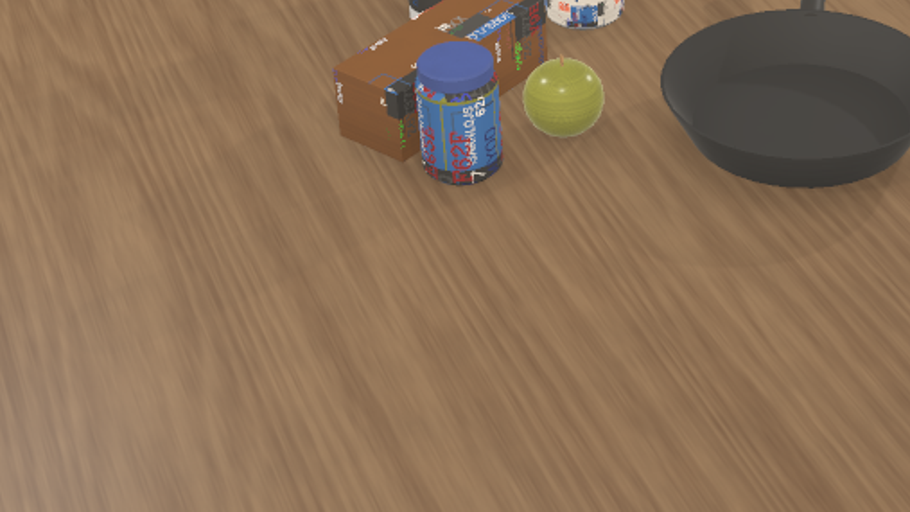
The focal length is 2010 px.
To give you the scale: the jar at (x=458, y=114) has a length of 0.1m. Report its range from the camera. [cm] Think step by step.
True span ≈ 10.0 cm, as given
Opposite edges: (453, 41), (463, 183)
Span in the image = √((463 − 453)² + (183 − 41)²) = 142 px
Distance from the camera = focal length × true span ÷ span in the image = 2010 × 10.0 ÷ 142 = 141.5 cm
